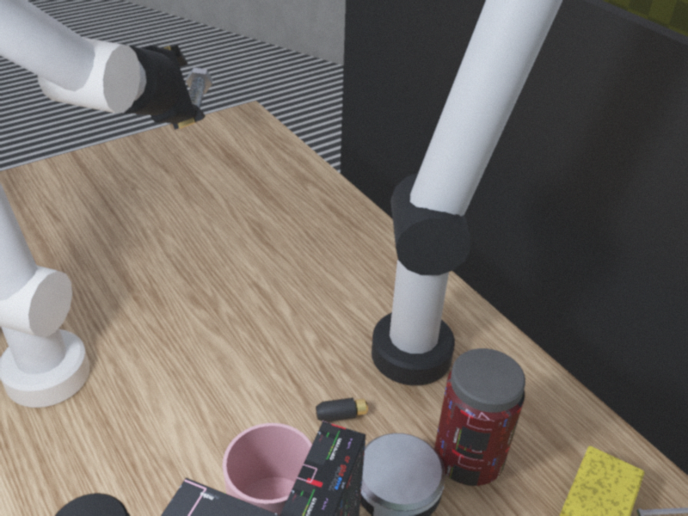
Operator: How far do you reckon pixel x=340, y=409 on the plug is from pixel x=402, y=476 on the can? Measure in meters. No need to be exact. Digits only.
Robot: 0.11
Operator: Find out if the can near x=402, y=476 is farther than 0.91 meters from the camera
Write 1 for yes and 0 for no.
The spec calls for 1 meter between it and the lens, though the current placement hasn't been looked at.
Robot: 0
